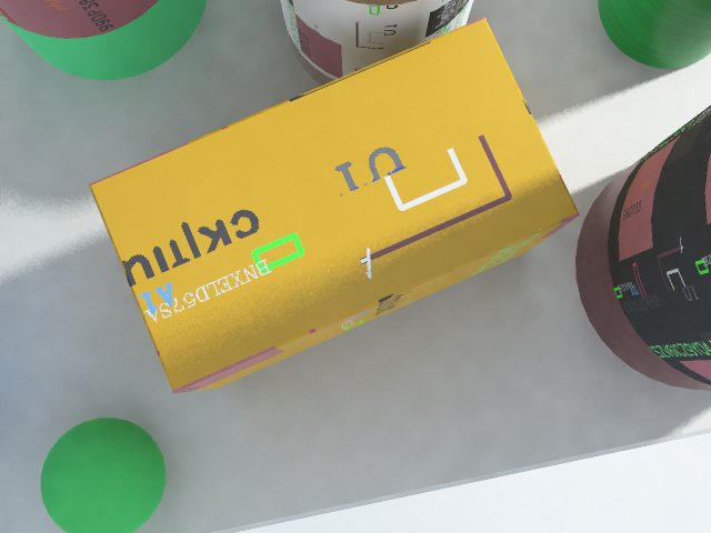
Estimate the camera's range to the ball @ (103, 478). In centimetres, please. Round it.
26 centimetres
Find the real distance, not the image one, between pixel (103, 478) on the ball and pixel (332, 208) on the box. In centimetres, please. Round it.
11 centimetres
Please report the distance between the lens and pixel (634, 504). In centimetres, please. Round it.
108 centimetres
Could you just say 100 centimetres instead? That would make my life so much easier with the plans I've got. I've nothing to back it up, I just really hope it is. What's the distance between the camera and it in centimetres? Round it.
108 centimetres
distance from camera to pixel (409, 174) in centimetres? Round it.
24 centimetres
